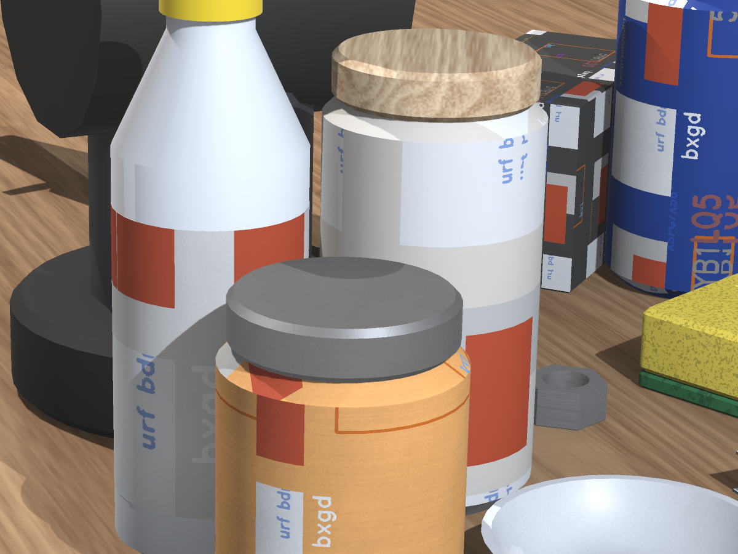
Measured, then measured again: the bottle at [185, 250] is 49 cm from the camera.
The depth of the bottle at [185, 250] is 49 cm.
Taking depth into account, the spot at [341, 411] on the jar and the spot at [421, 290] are 3 cm apart.
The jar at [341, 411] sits 45 cm from the camera.
